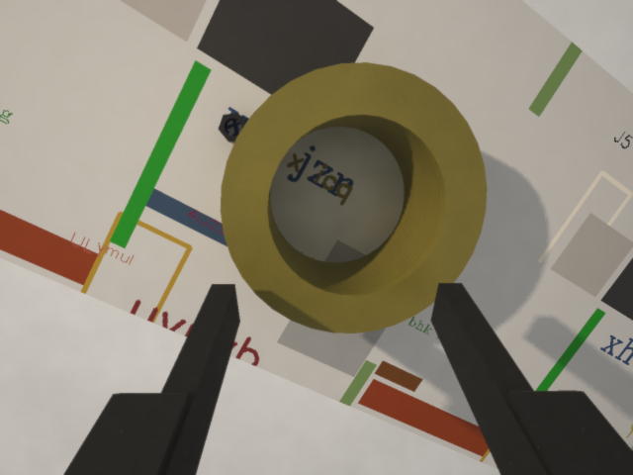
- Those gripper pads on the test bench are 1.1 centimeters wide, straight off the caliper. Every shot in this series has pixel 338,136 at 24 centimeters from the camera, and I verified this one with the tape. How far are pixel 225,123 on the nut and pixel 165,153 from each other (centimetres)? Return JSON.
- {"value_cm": 4.9}
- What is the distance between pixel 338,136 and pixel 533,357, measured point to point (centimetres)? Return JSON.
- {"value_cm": 27.1}
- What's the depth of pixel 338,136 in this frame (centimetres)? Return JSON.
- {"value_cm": 24}
